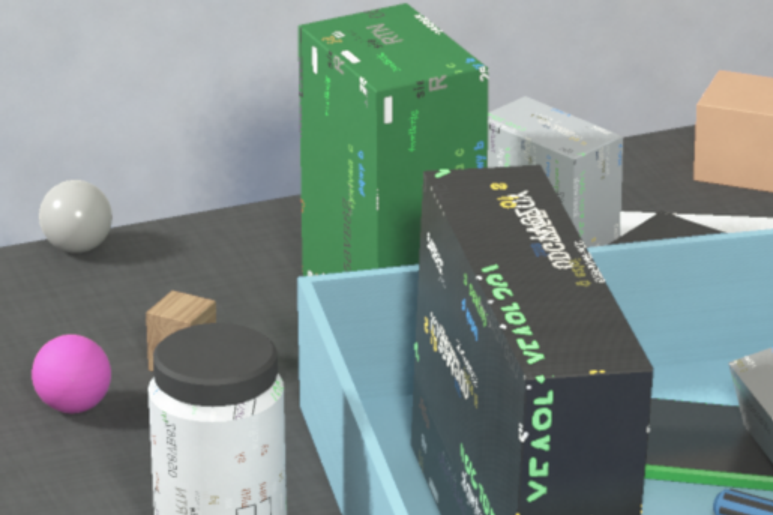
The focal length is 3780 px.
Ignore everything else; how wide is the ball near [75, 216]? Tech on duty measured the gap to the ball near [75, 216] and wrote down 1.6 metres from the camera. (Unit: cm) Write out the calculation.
Distance = 160.0 cm (from the question)
Opposite edges: (50, 191), (101, 242)
Apparent size = √((101 − 50)² + (242 − 191)²) = 72 px
Actual size = distance × apparent size / focal length = 160.0 × 72 / 3780 = 3.0 cm
